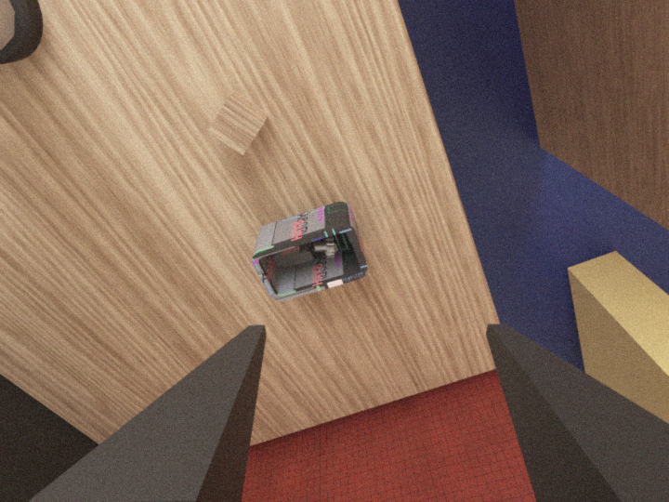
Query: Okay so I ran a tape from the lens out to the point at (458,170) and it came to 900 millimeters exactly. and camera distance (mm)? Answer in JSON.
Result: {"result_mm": 900}
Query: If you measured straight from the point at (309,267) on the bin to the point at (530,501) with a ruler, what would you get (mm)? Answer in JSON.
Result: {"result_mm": 320}
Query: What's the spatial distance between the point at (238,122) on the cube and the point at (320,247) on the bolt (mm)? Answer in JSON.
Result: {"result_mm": 133}
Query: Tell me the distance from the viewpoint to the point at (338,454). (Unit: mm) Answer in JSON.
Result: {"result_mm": 519}
